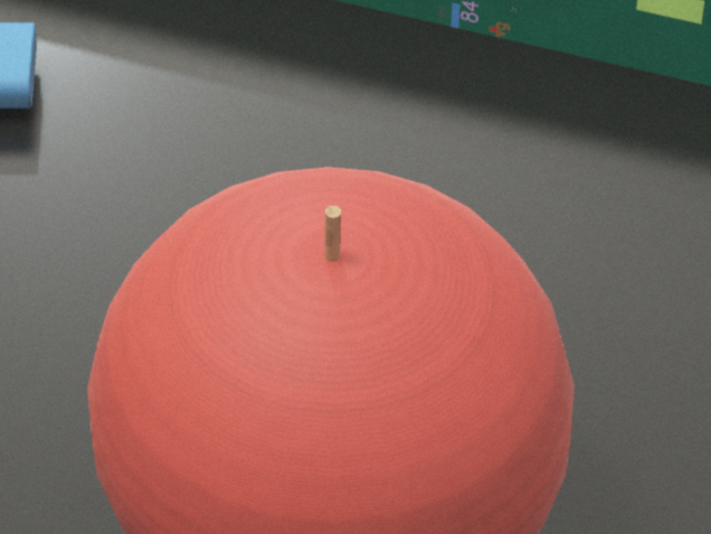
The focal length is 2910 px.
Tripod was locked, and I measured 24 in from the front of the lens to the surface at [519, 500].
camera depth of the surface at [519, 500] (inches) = 24
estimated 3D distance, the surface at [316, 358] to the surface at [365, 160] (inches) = 6.9
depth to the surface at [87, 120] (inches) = 30.2
